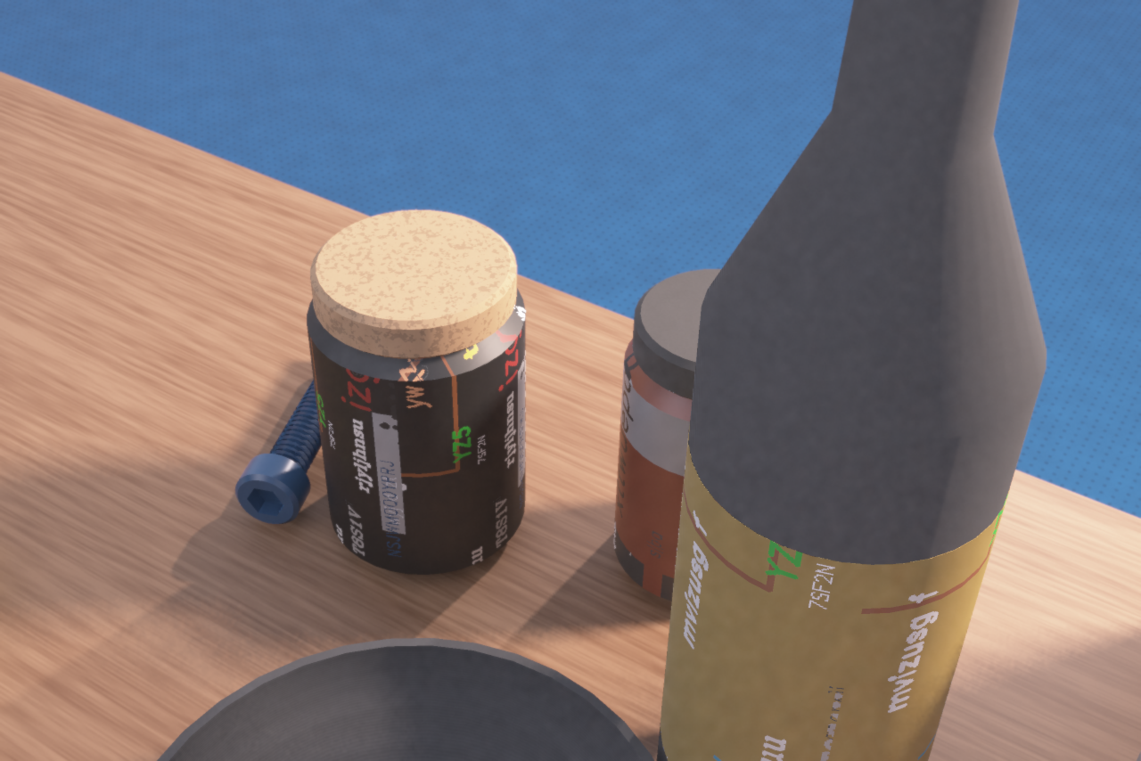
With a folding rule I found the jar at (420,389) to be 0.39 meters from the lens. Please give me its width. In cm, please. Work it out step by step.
Depth: about 39.0 cm (as stated)
Endpoints: (315, 392), (524, 392)
Size in the image = 524 - 315 = 209 px
Focal length: about 1410 px
Actual size = depth * size in the image / focal length = 39.0 * 209 / 1410 = 5.8 cm
